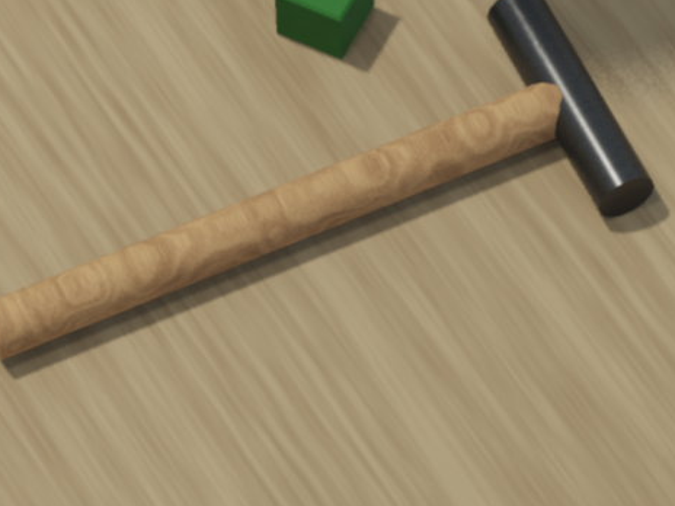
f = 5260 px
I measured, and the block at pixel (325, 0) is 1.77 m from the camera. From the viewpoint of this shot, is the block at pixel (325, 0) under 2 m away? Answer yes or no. Yes
